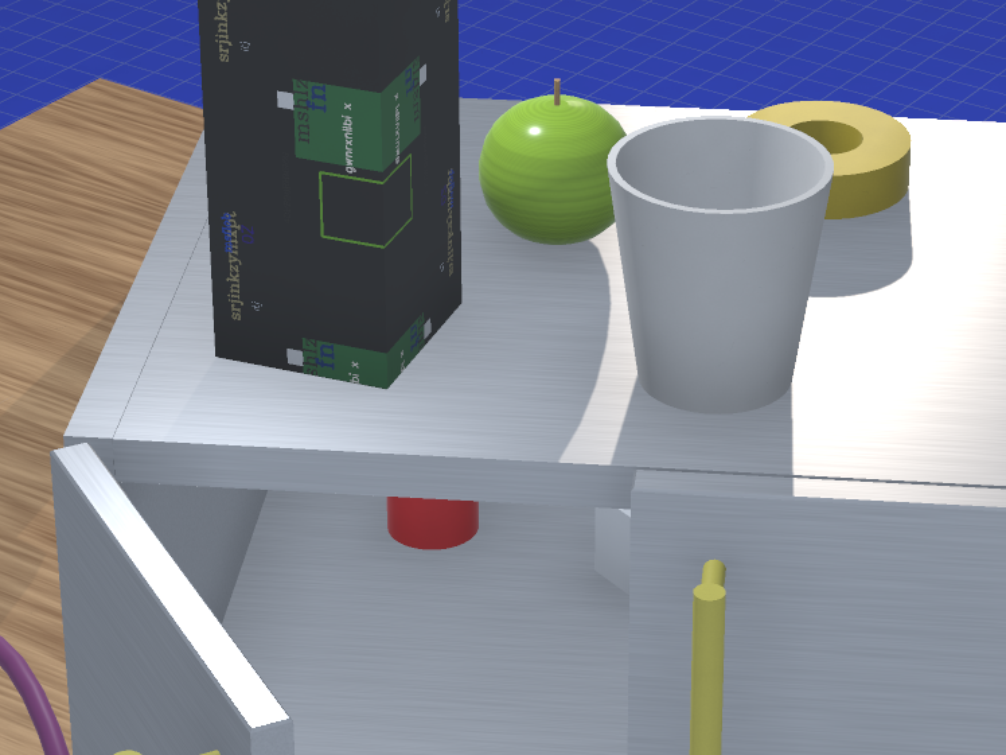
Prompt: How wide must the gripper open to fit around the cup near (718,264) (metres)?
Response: 0.067

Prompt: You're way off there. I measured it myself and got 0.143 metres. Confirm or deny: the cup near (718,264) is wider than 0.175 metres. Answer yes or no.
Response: No.

